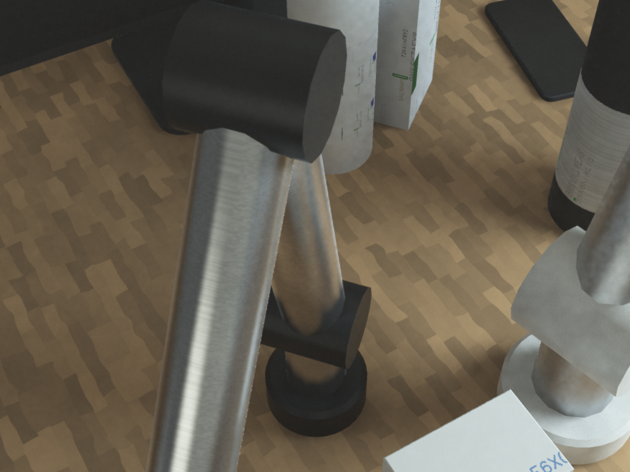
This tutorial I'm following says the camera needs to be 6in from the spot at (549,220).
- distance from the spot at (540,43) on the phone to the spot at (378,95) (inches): 8.1
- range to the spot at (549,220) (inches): 34.8
